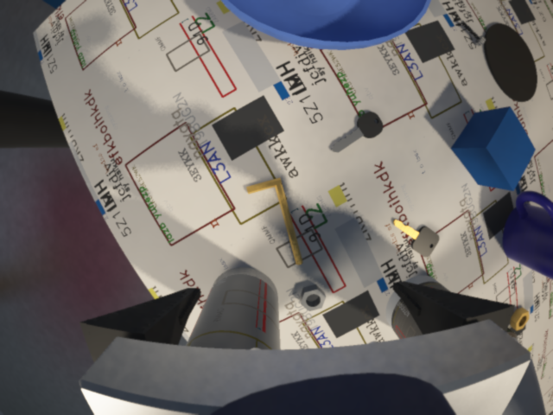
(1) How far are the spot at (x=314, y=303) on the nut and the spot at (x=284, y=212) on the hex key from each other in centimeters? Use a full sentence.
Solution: The 3D distance between the spot at (x=314, y=303) on the nut and the spot at (x=284, y=212) on the hex key comes to 8.5 centimetres.
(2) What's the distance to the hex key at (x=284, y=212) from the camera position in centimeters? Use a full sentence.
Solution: The distance between the lens and the hex key at (x=284, y=212) is 21.5 centimetres.
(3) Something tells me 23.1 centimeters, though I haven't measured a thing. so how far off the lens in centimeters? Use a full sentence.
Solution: The distance between the lens and the hex key at (x=284, y=212) is 21.5 centimetres.
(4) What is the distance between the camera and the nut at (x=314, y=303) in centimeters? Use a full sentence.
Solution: Along the camera's viewing axis, the nut at (x=314, y=303) is 22.9 centimetres out.
